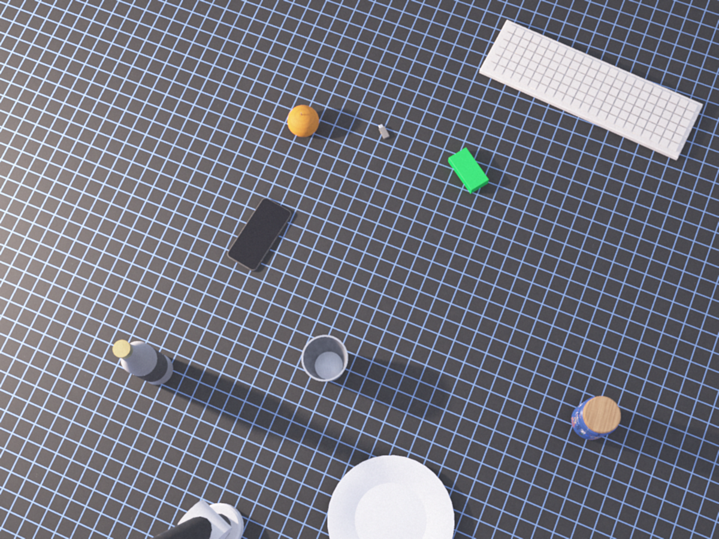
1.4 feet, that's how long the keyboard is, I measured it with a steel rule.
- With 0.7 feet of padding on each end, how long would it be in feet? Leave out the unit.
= 2.8
